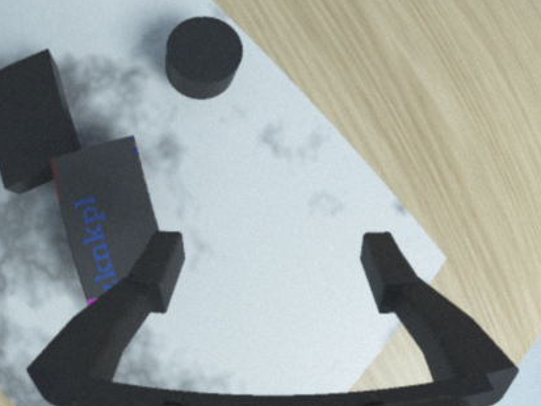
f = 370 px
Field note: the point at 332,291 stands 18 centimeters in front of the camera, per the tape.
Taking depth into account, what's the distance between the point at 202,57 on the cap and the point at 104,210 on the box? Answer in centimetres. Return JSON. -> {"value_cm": 8}
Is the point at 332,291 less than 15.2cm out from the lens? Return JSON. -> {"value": false}
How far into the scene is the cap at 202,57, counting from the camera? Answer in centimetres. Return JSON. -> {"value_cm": 15.3}
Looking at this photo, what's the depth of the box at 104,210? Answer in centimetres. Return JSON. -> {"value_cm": 12.3}
